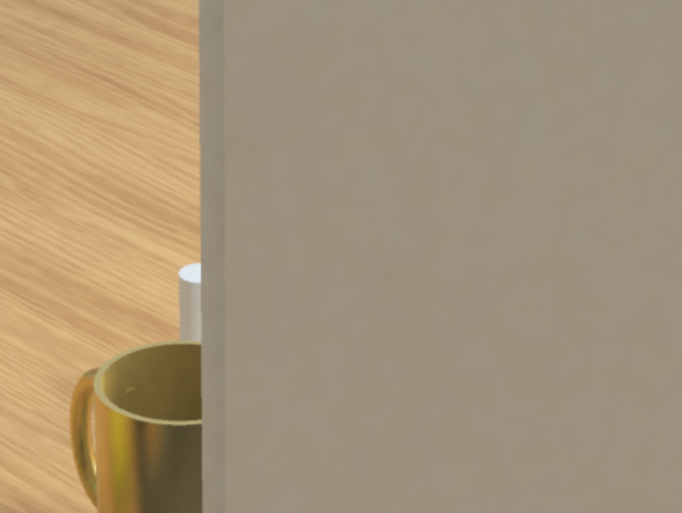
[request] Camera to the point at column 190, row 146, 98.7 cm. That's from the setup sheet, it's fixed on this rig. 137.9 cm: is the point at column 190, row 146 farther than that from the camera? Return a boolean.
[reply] False
